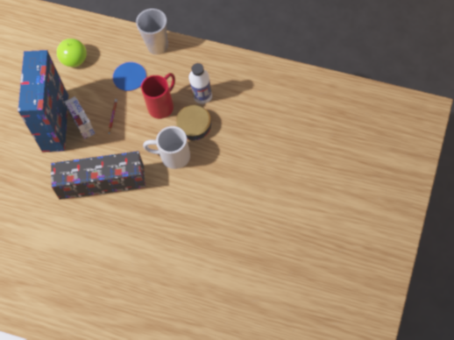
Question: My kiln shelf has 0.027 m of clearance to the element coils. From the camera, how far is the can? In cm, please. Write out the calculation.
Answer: True size: about 7.6 cm
Endpoints: (183, 131), (207, 112)
Size in the image = sqrt((207 - 183)^2 + (131 - 112)^2) = 31 px
Focal length: about 890 px
Distance from the camera = focal length * true size / size in the image = 890 * 7.6 / 31 = 218.2 cm
